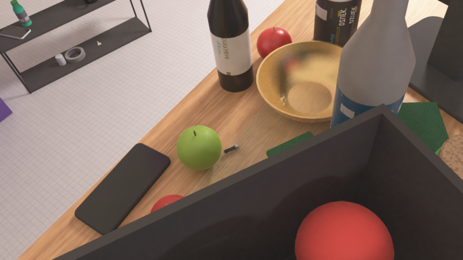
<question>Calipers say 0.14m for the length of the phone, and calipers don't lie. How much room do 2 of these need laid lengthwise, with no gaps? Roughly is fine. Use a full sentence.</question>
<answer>That would be 0.28m.</answer>
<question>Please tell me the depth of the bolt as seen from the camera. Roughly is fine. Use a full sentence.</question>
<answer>The bolt has a depth from the camera of 0.58m.</answer>
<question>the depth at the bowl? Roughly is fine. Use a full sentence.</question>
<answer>Along the camera's viewing axis, the bowl is 0.65m out.</answer>
